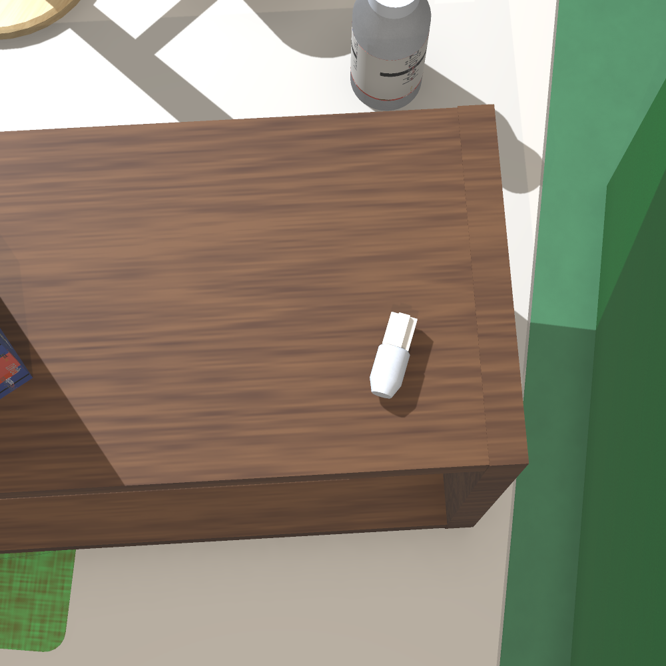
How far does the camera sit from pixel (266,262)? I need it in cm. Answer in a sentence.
It's about 59 centimeters away.

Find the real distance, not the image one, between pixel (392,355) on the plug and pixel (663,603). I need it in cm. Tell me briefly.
Roughly 66.5 centimeters.

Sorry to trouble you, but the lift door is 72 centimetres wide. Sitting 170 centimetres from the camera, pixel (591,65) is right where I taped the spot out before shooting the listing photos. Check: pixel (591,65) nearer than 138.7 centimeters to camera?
No

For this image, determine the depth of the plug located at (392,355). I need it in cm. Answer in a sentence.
The depth is 55.1 centimeters.

